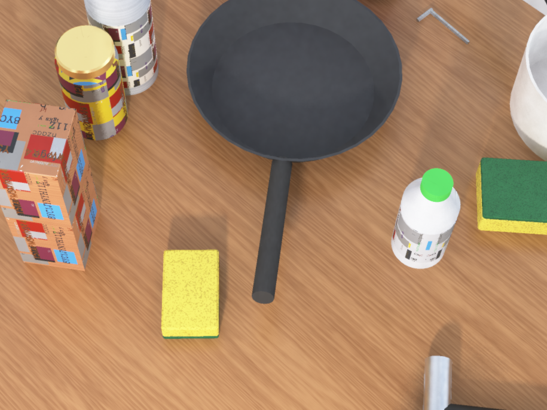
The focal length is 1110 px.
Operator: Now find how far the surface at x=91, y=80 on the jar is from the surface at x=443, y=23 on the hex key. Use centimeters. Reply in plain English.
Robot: It comes to 43.9 cm.
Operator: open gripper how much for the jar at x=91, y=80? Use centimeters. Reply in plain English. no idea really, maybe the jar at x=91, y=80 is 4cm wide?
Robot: Around 6.3 cm, I'd say.
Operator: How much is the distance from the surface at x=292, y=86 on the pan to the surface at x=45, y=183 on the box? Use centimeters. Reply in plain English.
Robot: Roughly 37.3 cm in a straight line.
